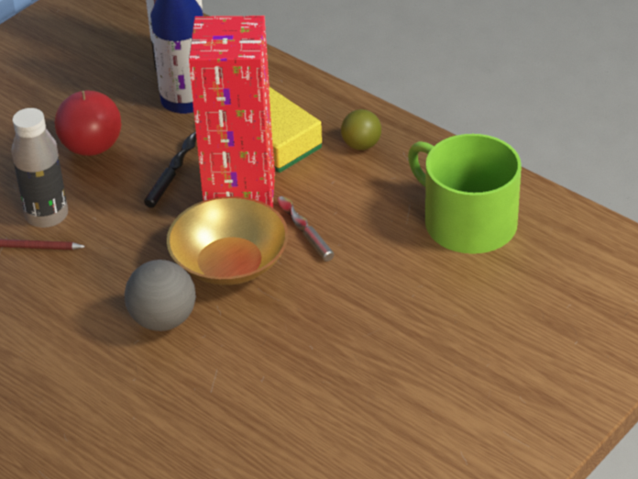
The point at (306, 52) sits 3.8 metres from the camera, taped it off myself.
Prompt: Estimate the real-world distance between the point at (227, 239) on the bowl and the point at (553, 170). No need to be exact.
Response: It comes to 1.7 metres.

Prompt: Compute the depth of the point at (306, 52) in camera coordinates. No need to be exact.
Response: 3.8 metres.

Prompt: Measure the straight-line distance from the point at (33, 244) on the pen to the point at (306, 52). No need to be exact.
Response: 2 metres

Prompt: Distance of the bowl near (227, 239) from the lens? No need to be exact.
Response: Depth: 1.8 metres.

